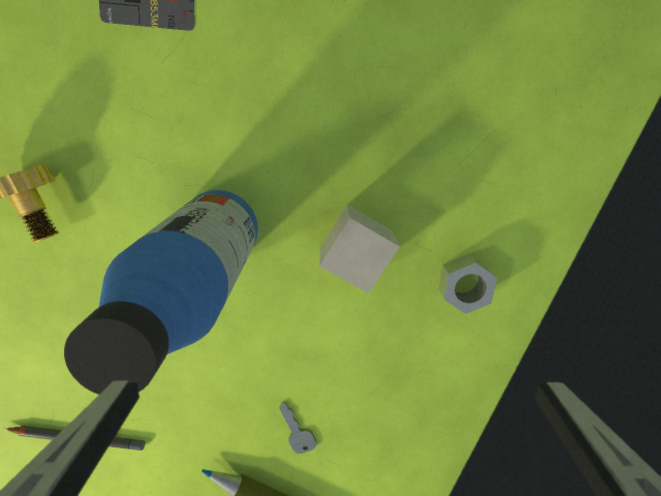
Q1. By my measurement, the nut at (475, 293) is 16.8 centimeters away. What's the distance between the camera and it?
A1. 16.8 centimeters

